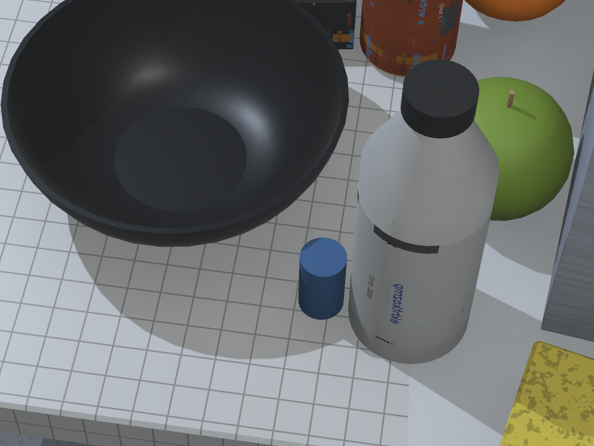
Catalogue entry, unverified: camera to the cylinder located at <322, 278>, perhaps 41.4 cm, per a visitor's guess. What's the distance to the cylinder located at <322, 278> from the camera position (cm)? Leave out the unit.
68

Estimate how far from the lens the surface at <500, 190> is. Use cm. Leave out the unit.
70.2

